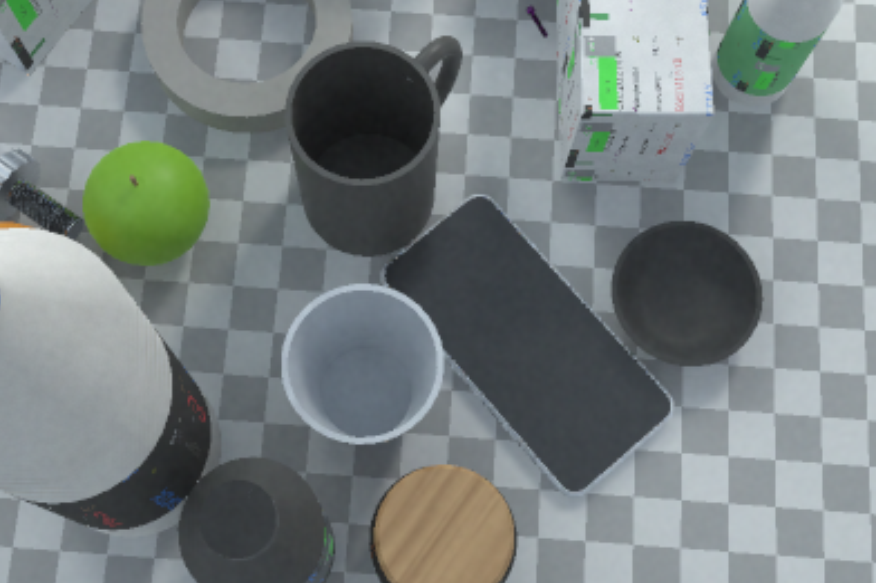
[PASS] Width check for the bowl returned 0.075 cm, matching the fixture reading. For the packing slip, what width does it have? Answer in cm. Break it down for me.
0.075 cm can't be right, so I'll go by the picture.
Depth ≈ 69.2 cm
Edges: (613, 293), (760, 293)
Apparent size = 760 − 613 = 147 px
Focal length ≈ 1350 px
True size = depth × apparent size ÷ focal length = 69.2 × 147 ÷ 1350 = 7.5 cm
